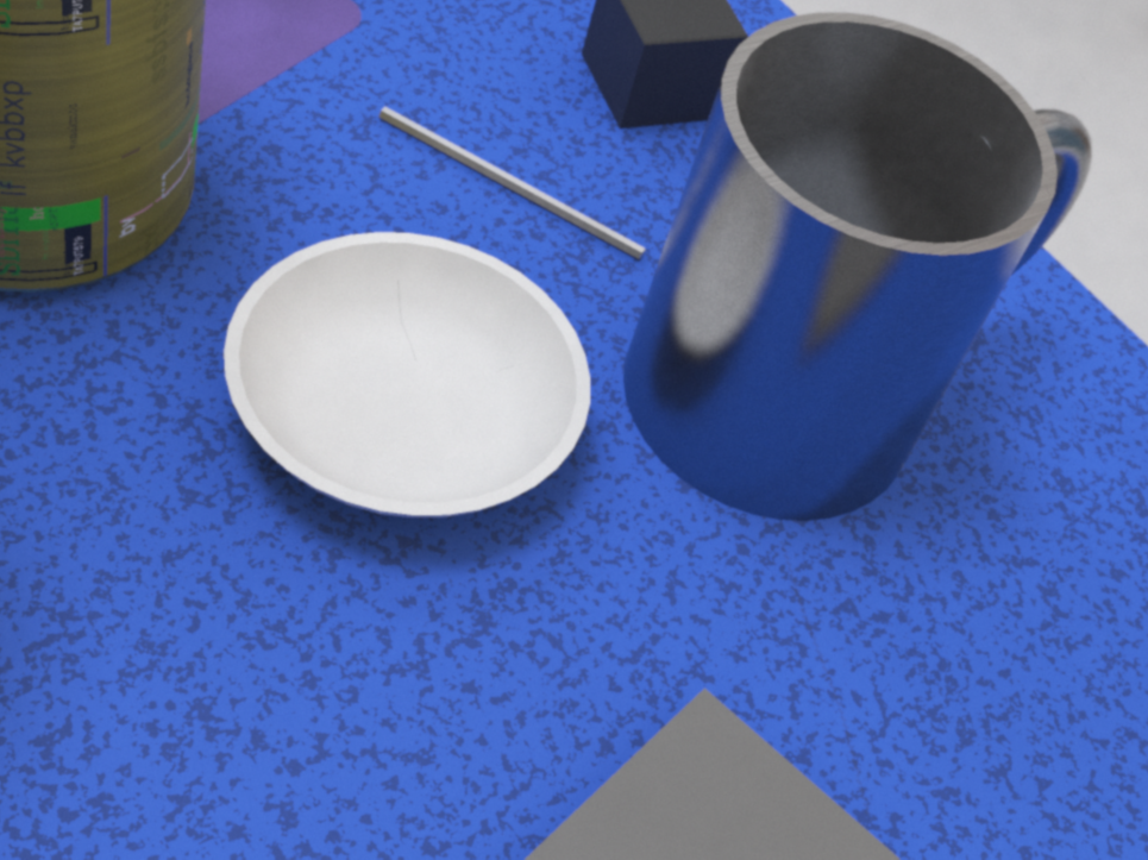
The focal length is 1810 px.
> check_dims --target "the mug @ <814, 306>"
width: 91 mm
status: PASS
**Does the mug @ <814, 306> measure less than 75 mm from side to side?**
no

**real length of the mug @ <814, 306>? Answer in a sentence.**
The overall length of the mug @ <814, 306> works out to 149 mm.

